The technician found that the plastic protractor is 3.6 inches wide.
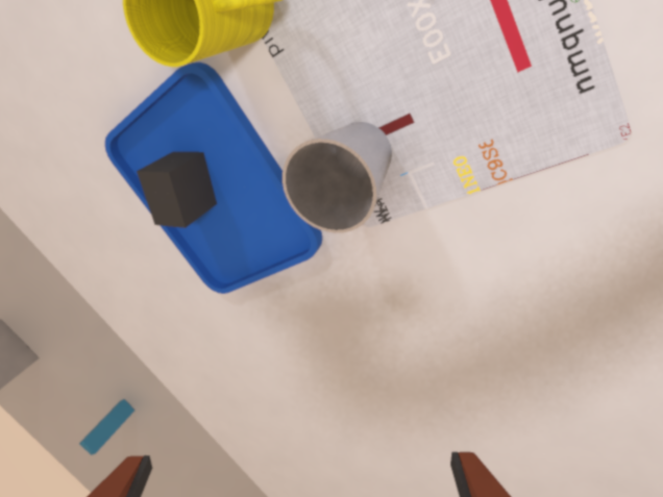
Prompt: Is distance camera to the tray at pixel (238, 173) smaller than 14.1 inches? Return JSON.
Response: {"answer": false}

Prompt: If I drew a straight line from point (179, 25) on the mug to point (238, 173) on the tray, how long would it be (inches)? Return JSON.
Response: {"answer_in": 6.7}

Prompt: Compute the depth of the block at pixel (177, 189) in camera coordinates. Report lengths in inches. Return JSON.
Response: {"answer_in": 20.4}

